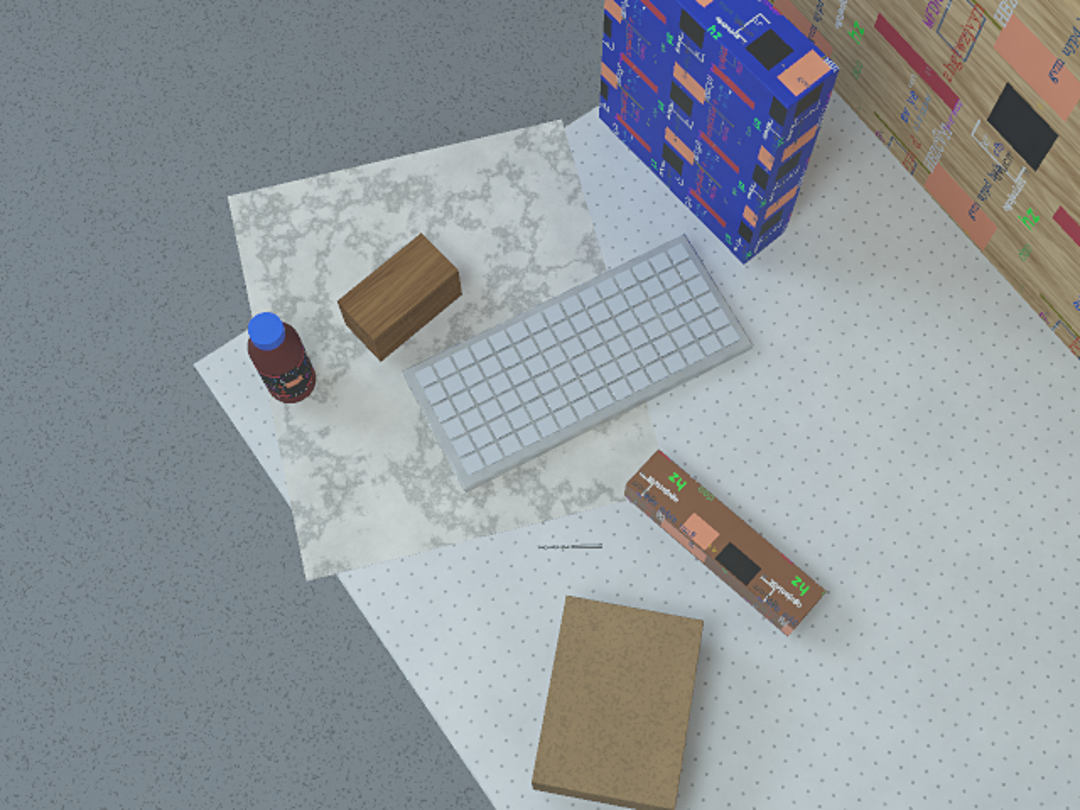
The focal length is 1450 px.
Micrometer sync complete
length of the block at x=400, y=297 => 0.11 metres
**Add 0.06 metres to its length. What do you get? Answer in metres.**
0.17 metres

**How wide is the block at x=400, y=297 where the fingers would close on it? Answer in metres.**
Around 0.07 metres

